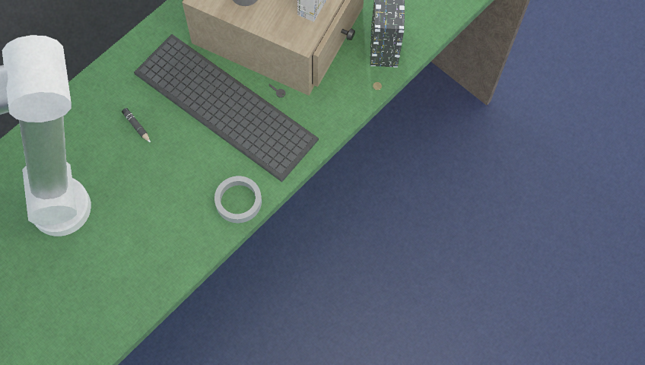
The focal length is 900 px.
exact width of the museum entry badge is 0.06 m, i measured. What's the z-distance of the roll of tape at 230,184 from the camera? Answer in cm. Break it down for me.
Real size ~ 9.9 cm
Edges: (214, 199), (261, 199)
Size in the image = 261 - 214 = 47 px
Distance from the camera = focal length * real size / size in the image = 900 * 9.9 / 47 = 189.6 cm
